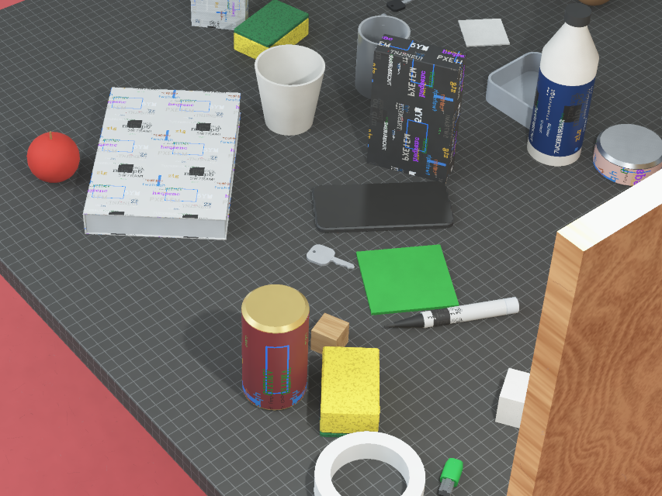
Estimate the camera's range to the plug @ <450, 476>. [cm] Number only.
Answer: 141.2
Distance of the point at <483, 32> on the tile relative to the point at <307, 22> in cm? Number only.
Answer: 24
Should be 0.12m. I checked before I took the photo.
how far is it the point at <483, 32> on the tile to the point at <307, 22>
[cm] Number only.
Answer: 12
